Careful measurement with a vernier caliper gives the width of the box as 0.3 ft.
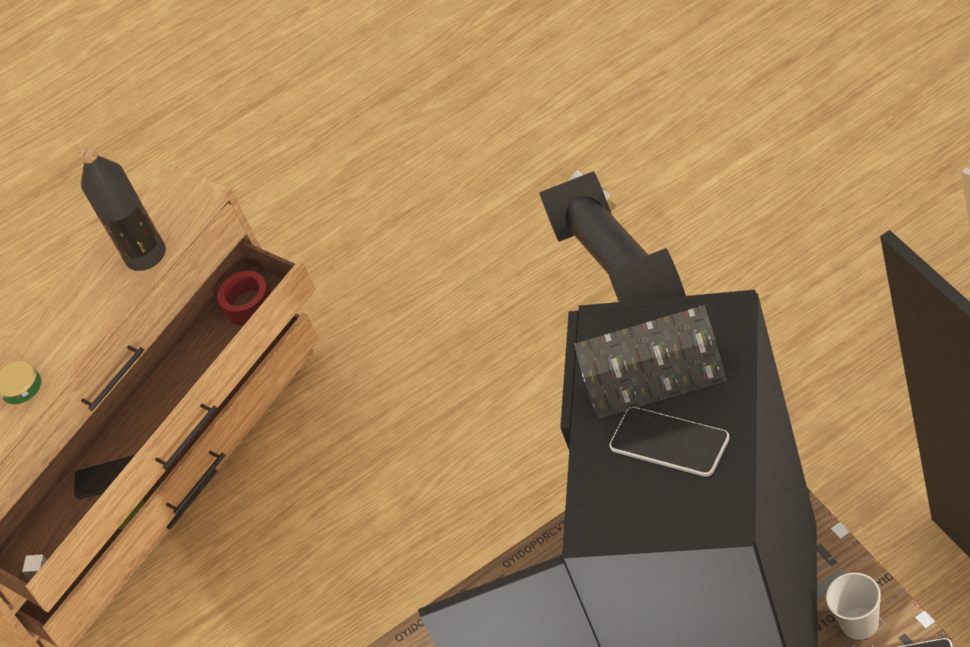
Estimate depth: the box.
8.4 ft
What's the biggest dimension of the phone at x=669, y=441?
0.4 ft
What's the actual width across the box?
0.3 ft
